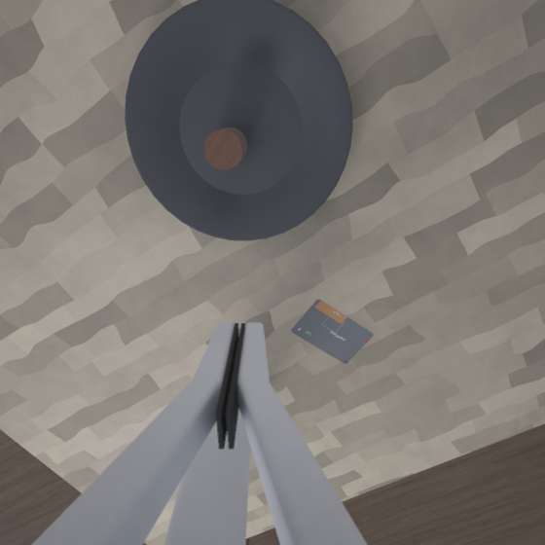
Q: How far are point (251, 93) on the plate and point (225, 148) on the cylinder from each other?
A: Around 73 mm
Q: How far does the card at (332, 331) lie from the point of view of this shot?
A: Around 412 mm
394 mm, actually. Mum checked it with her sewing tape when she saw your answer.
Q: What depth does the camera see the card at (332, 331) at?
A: 394 mm
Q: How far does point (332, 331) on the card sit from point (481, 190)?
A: Around 207 mm
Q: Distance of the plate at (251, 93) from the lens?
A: Around 294 mm
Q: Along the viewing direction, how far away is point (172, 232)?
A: Around 347 mm
